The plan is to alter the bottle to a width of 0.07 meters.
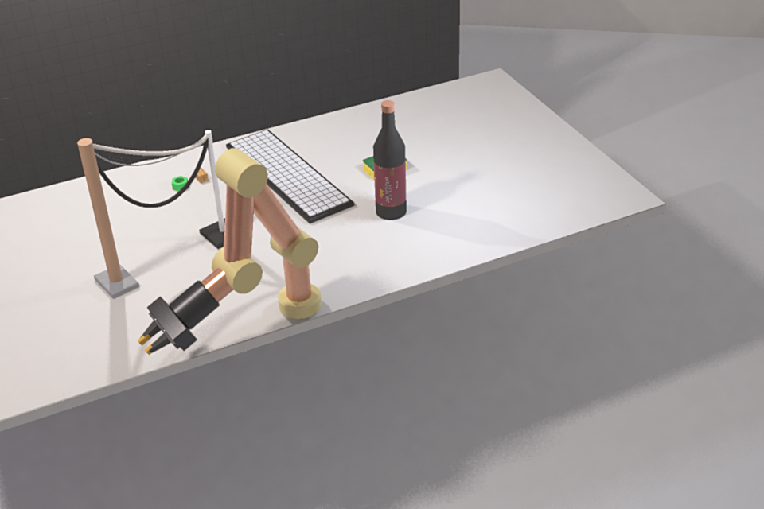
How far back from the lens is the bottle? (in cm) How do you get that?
Real span ~ 7.4 cm
Opposite edges: (373, 160), (405, 159)
Apparent span = sqrt((405 - 373)**2 + (160 - 159)**2) = 32 px
Focal length ~ 1100 px
Depth = focal length * real span / apparent span = 1100 * 7.4 / 32 = 254.4 cm
